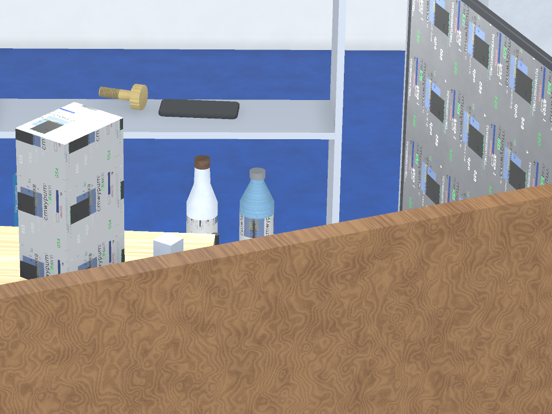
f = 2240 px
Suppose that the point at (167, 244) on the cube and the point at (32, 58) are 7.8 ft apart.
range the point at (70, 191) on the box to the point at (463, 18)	1.2 ft.
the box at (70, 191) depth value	5.4 ft.
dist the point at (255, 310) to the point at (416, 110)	2.5 ft.
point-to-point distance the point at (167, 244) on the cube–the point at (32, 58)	7.8 ft.
